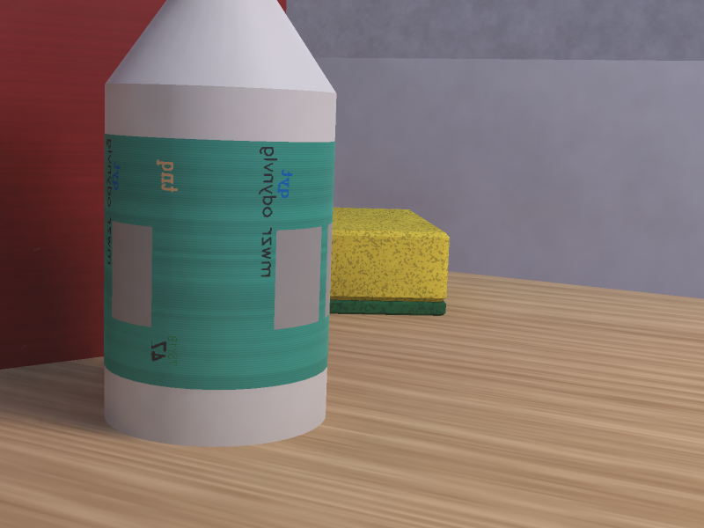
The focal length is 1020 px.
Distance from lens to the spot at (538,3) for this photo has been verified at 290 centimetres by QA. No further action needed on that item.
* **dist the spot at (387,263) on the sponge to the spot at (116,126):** 20.6 centimetres
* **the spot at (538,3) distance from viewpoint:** 290 centimetres
